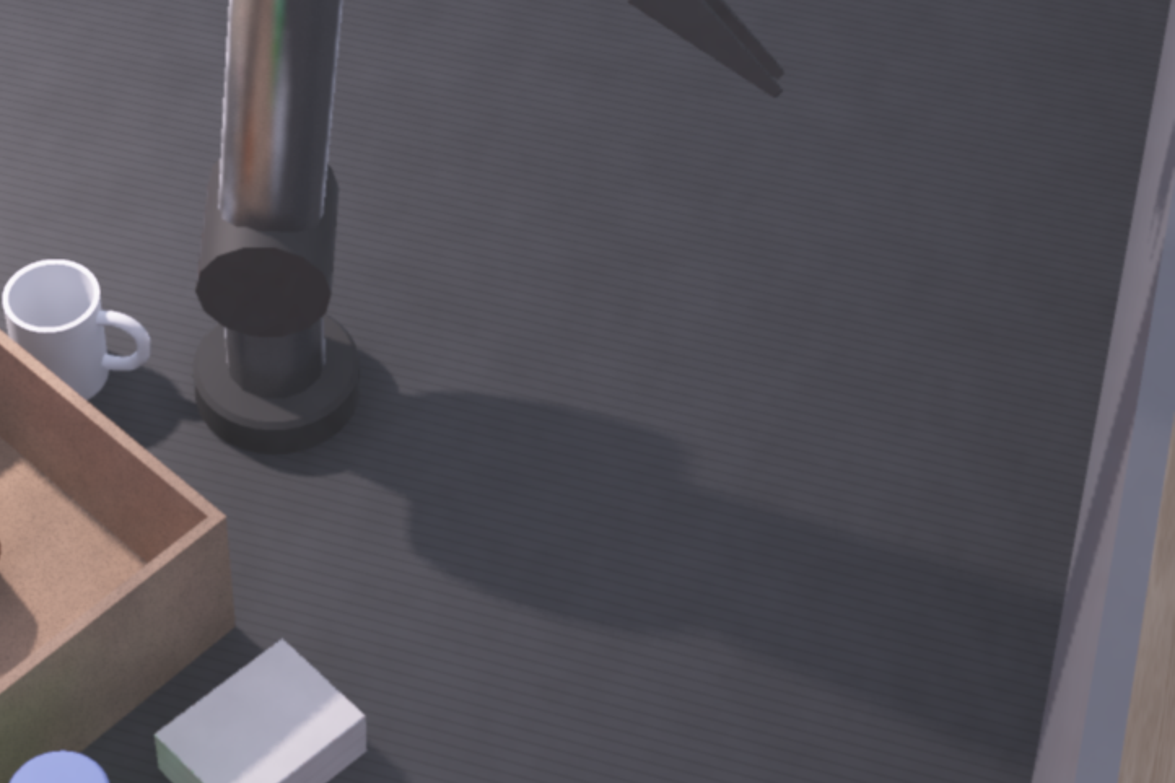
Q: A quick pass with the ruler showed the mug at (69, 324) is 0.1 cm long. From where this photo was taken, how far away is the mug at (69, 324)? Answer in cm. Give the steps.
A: 0.1 cm can't be right, so I'll go by the picture.
Real size: about 9.8 cm
Edge pixels: (17, 273), (114, 370)
Size in pixels = sqrt((114 - 17)^2 + (370 - 273)^2) = 137 px
Focal length: about 2750 px
Distance = focal length * real size / size in pixels = 2750 * 9.8 / 137 = 196.7 cm
